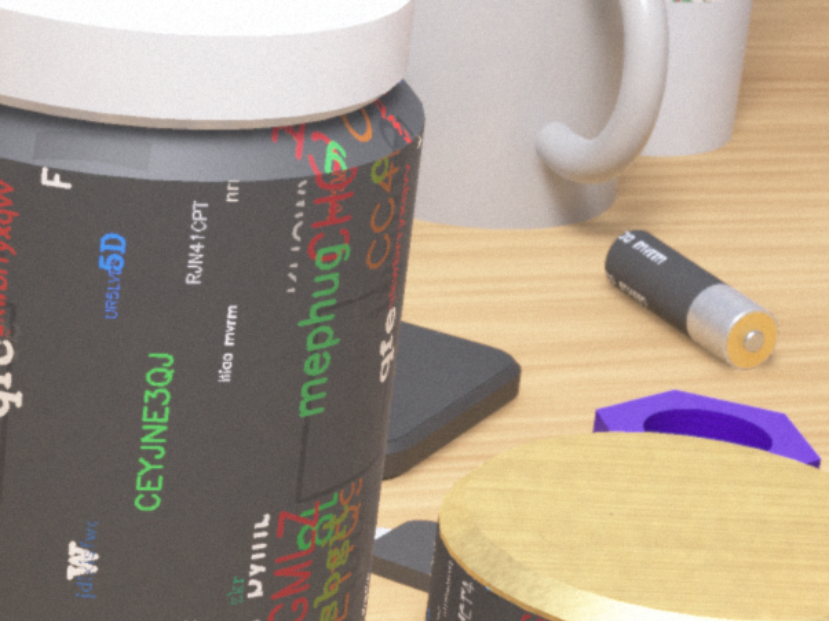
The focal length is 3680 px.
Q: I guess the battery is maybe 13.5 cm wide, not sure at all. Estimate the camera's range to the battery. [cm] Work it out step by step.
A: Physical size ≈ 1.4 cm
Edges: (673, 326), (708, 273)
Size in the image = √((708 − 673)² + (326 − 273)²) = 64 px
Depth = focal length × physical size / size in the image = 3680 × 1.4 / 64 = 80.5 cm
